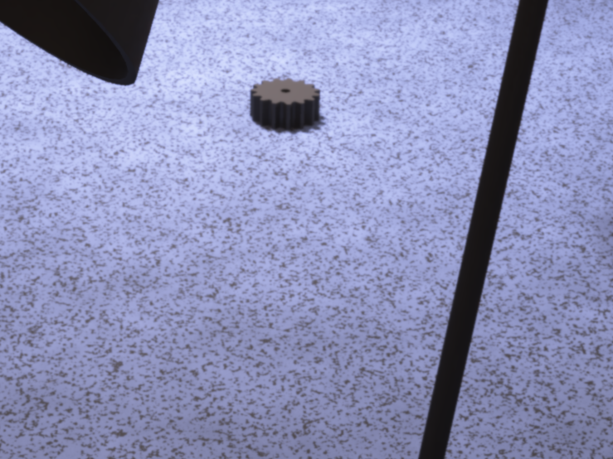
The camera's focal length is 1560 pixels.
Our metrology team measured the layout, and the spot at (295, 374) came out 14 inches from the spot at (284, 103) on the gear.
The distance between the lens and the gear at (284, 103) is 47 inches.
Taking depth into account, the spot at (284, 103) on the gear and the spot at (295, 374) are 14 inches apart.
